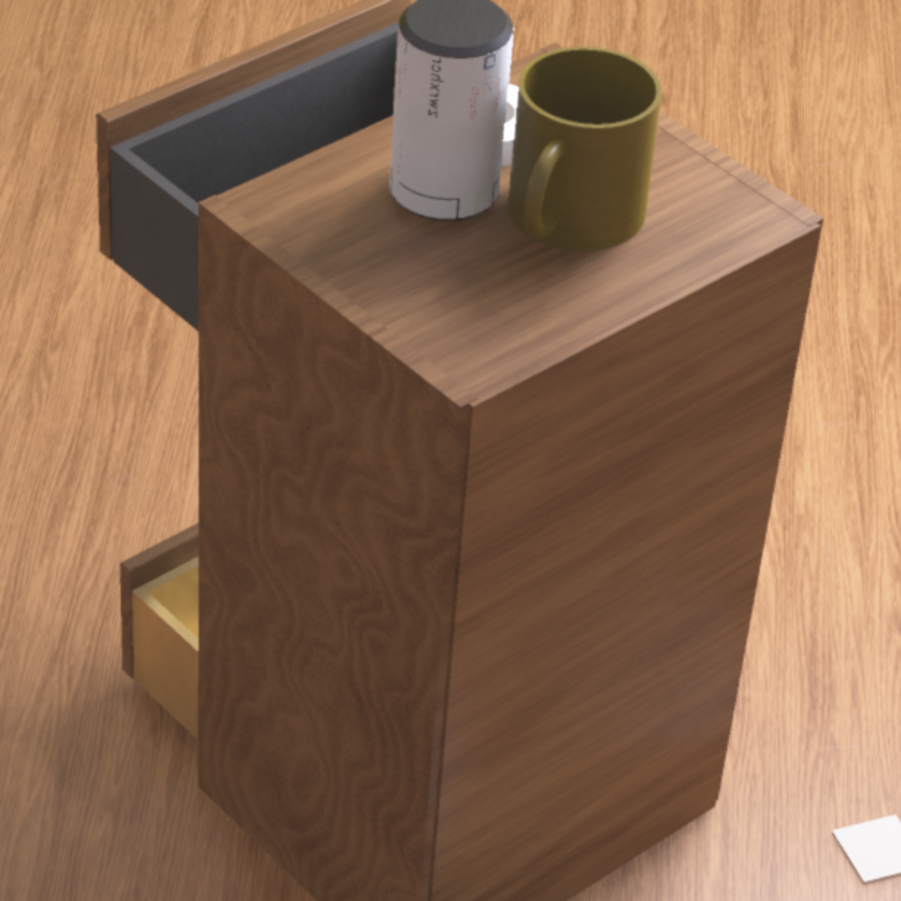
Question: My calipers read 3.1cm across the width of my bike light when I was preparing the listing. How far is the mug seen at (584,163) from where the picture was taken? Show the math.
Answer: True size ≈ 8.1 cm
Edge pixels: (513, 142), (653, 155)
Size in the image = √((653 − 513)² + (155 − 142)²) = 141 px
Focal length ≈ 2960 px
Distance from the camera = focal length × true size ÷ size in the image = 2960 × 8.1 ÷ 141 = 170.0 cm
